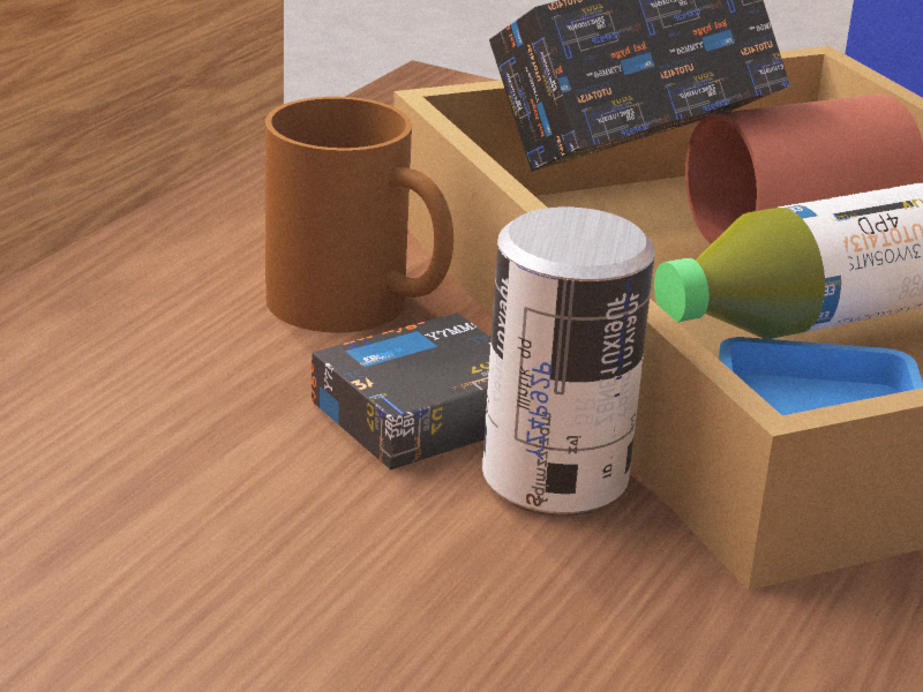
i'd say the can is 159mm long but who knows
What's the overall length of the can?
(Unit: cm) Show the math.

Distance ≈ 75.7 cm
Endpoints: (557, 516), (579, 207)
Size in the image = √((579 − 557)² + (516 − 207)²) = 310 px
Focal length ≈ 1750 px
Actual size = distance × size in the image ÷ focal length = 75.7 × 310 ÷ 1750 = 13.4 cm
